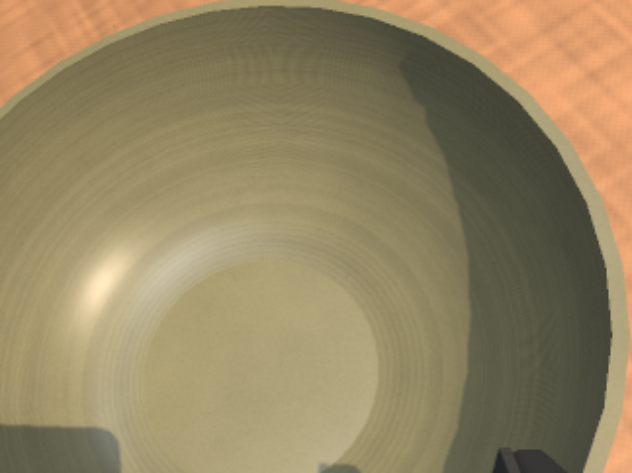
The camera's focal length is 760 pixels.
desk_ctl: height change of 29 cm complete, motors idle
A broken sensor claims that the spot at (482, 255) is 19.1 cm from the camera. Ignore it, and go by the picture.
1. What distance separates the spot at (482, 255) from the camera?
The z-distance from the camera to the spot at (482, 255) is 19.5 cm.
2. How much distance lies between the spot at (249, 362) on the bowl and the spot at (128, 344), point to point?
Between the spot at (249, 362) on the bowl and the spot at (128, 344), the distance is 3.7 cm.
